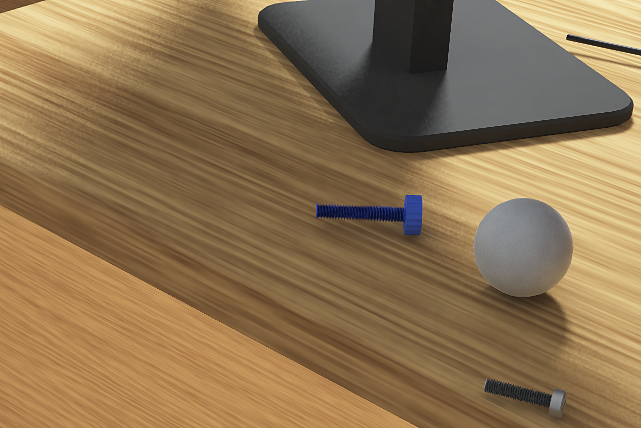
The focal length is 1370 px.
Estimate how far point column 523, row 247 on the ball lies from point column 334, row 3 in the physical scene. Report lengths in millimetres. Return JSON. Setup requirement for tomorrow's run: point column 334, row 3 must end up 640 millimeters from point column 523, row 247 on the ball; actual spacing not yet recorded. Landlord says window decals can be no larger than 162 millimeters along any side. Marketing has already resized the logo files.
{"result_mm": 369}
